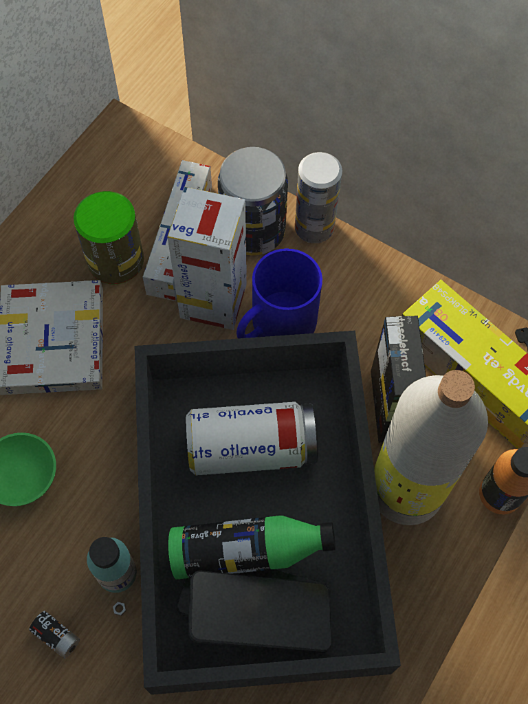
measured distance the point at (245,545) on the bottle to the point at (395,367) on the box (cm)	25
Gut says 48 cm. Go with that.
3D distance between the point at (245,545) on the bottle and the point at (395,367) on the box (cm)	25
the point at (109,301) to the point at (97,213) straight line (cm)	13
